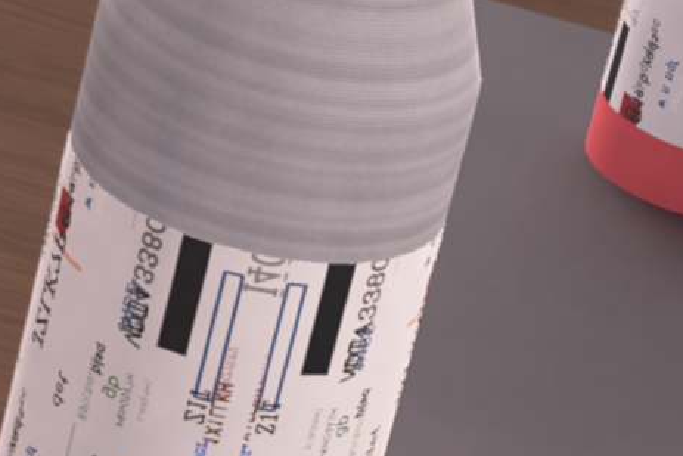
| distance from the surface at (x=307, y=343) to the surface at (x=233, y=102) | 4 cm |
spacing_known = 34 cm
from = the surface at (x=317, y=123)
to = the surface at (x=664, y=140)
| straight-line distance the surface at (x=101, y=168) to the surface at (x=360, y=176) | 4 cm |
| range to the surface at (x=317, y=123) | 68 cm |
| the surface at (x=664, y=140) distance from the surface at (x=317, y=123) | 34 cm |
